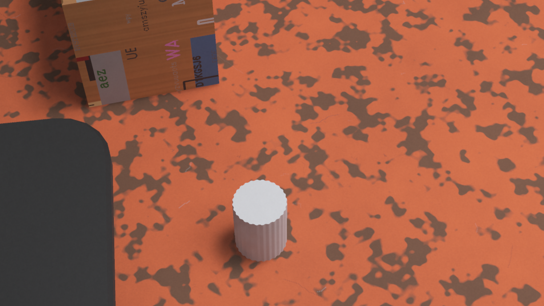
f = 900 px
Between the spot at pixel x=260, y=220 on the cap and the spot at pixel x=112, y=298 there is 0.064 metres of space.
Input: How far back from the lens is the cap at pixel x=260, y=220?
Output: 0.342 metres
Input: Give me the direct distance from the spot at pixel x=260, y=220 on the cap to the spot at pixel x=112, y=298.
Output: 0.064 metres
